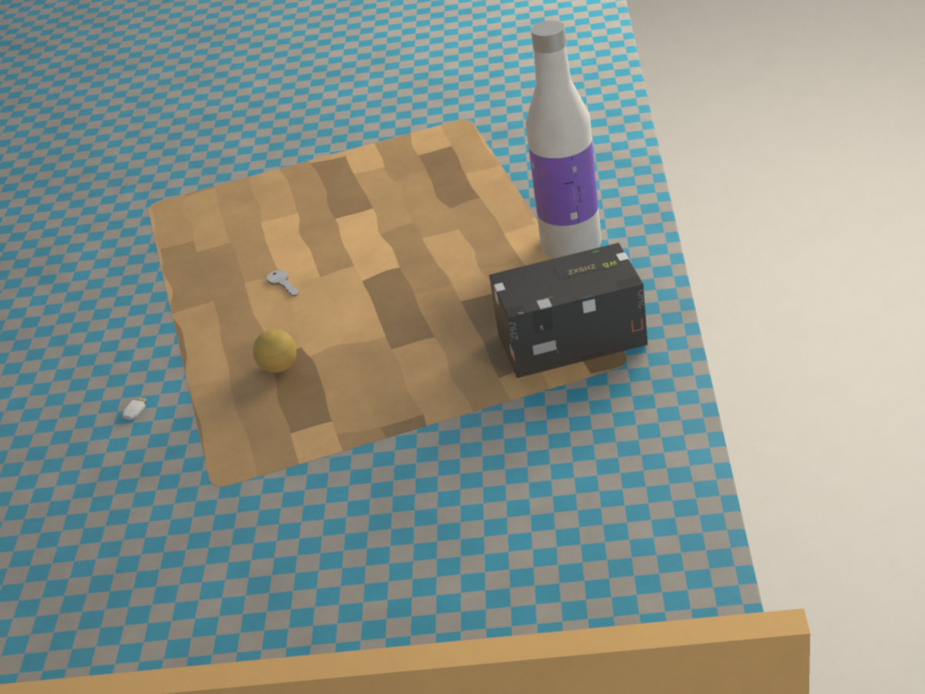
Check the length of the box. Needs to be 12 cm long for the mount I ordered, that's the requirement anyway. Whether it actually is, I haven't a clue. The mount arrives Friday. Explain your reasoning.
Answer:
Distance from the camera ≈ 123.5 cm
Edge pixels: (497, 327), (644, 291)
Size in the image = √((644 - 497)² + (327 - 291)²) = 151 px
Focal length ≈ 1420 px
Actual size = distance from the camera · size in the image / focal length = 123.5 · 151 / 1420 = 13.1 cm
